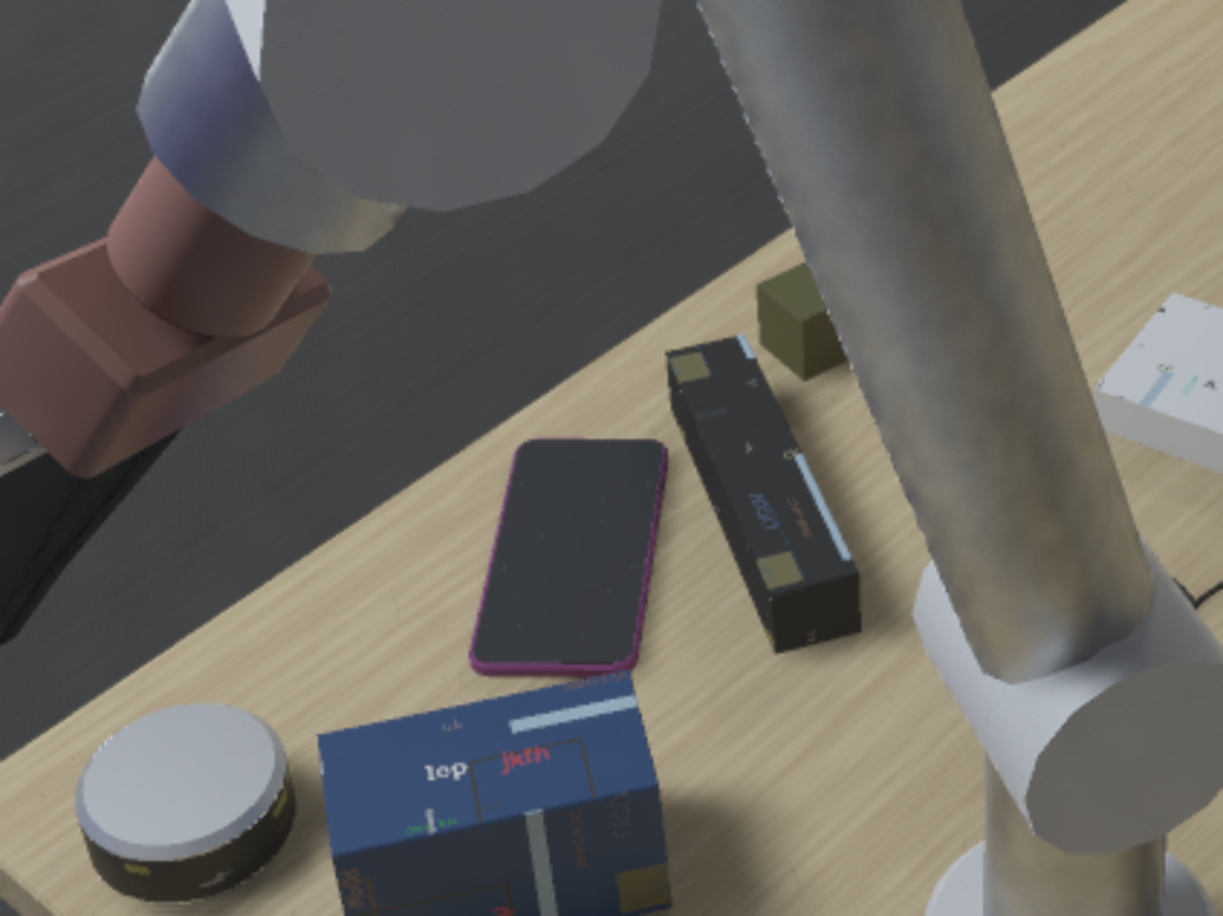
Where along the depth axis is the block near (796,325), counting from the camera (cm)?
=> 128.2 centimetres
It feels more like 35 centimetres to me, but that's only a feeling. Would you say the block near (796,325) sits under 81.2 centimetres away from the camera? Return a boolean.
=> False
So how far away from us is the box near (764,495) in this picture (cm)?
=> 117.3 centimetres
